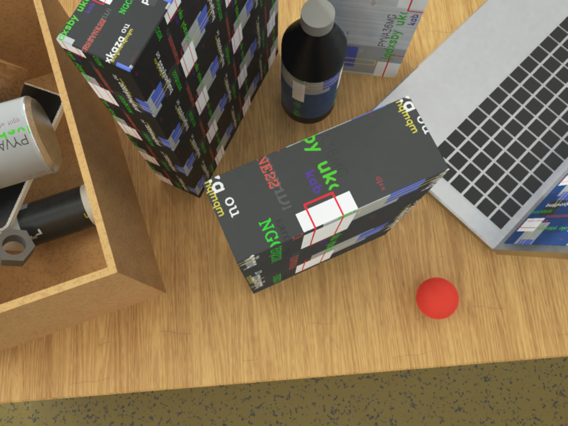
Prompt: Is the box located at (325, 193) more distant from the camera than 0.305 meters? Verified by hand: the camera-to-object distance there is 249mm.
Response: no

